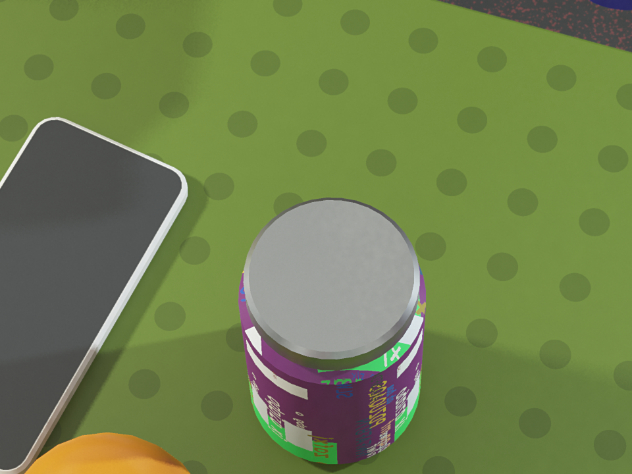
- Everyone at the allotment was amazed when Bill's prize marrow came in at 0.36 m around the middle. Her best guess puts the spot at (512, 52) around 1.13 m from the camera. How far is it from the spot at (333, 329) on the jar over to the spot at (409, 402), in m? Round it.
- Approximately 0.09 m
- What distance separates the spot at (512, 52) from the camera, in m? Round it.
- Approximately 0.95 m
